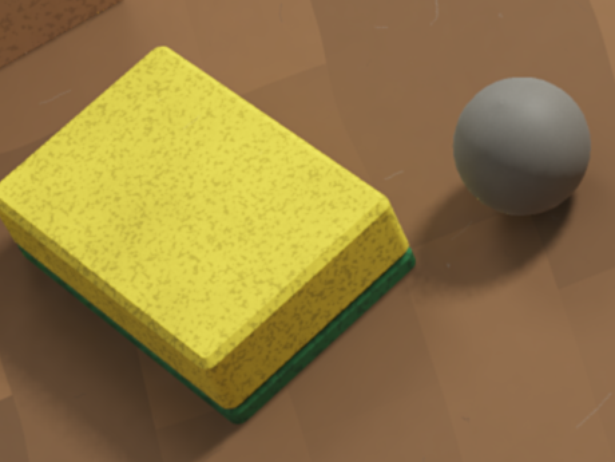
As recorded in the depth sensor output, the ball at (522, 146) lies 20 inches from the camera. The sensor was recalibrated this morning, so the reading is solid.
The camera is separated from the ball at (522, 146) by 20 inches.
